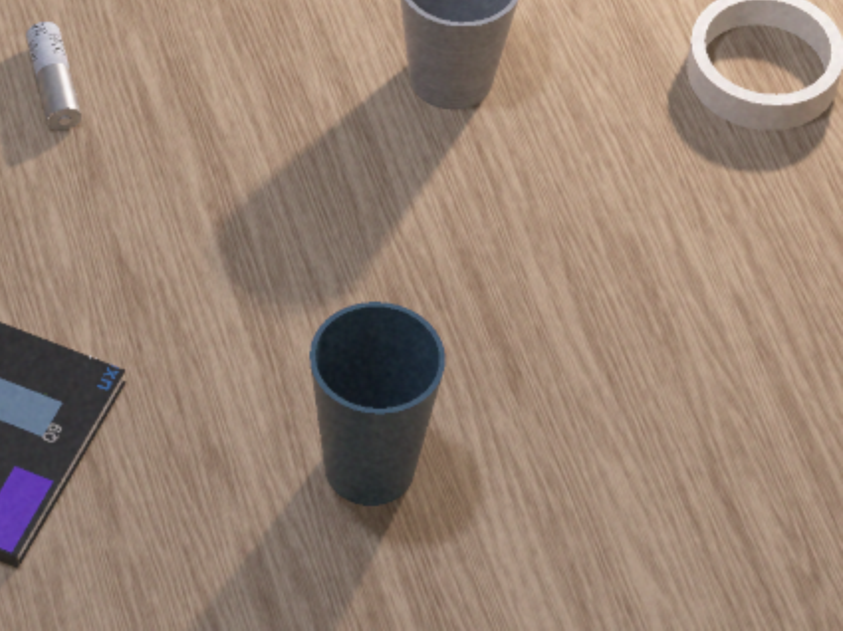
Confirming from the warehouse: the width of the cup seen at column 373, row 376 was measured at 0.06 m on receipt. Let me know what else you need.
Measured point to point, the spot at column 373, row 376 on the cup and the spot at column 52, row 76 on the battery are 0.28 m apart.
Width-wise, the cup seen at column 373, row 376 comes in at 0.06 m.
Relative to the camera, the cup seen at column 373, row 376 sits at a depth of 1.57 m.
